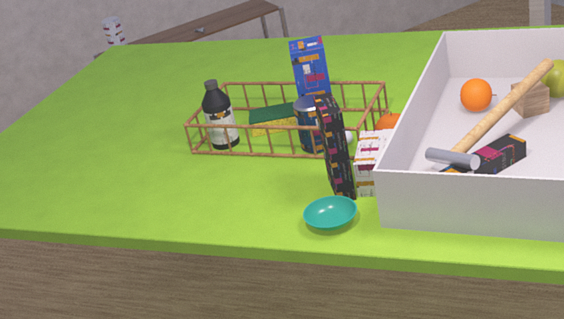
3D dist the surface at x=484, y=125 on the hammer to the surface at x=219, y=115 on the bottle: 1.9 feet
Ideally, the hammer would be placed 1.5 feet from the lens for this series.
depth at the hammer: 4.5 feet
